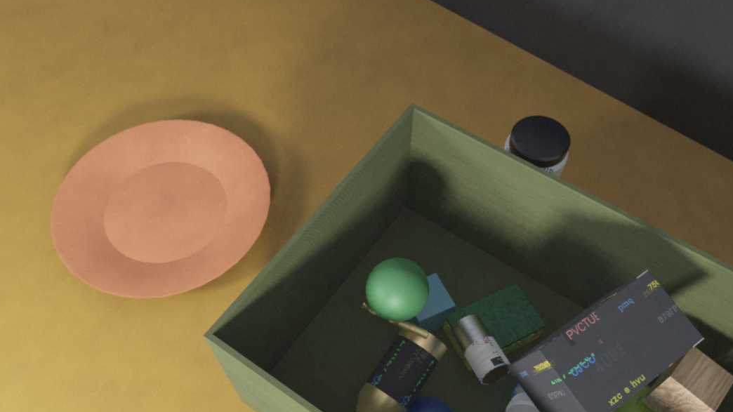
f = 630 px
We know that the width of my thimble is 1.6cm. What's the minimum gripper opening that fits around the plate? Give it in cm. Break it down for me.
Distance ≈ 73.7 cm
Edges: (60, 258), (259, 159)
Apparent size = √((259 - 60)² + (258 - 159)²) = 222 px
Real size = distance · apparent size / focal length = 73.7 · 222 / 630 = 26.0 cm
